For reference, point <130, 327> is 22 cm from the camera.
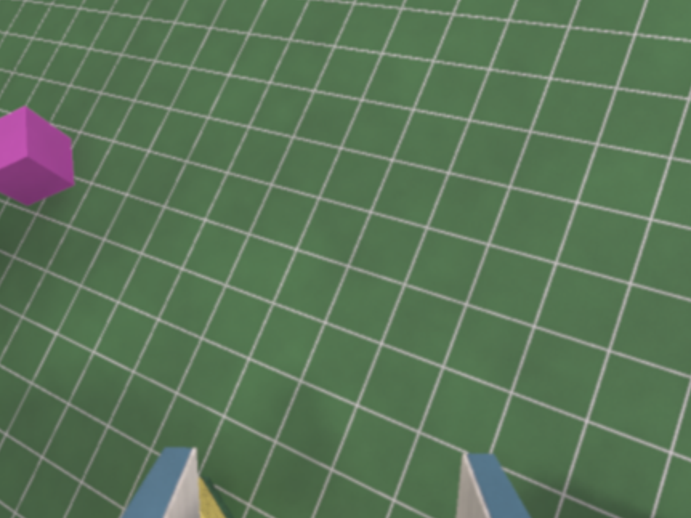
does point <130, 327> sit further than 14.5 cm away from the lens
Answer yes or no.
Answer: yes
